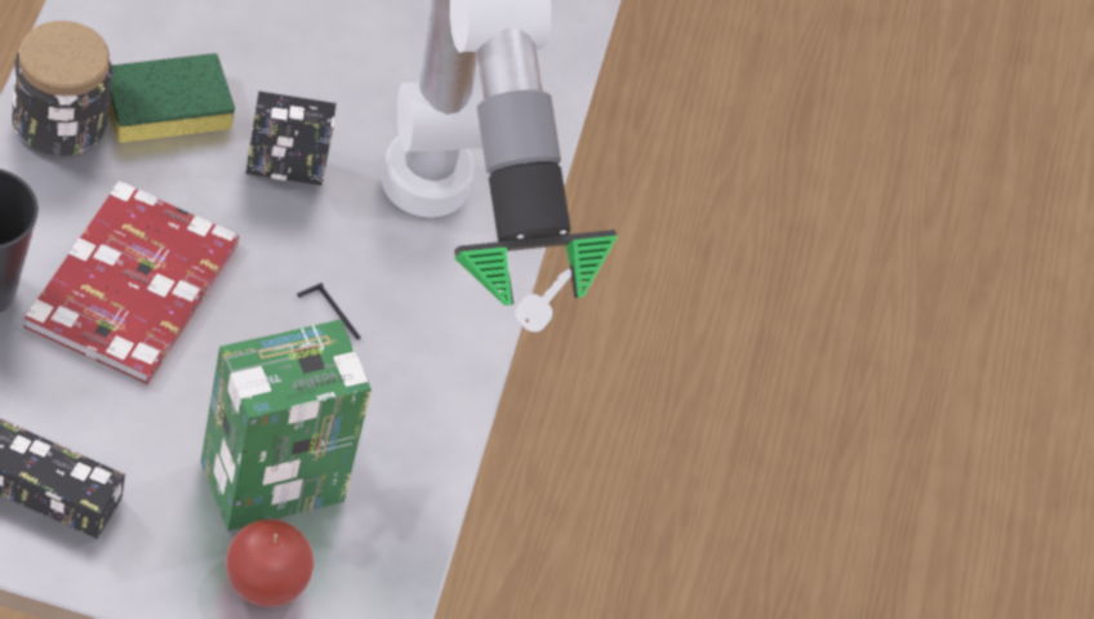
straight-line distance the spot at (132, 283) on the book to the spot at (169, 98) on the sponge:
0.2 m.
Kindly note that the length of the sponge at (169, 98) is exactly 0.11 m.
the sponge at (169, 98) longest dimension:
0.11 m.
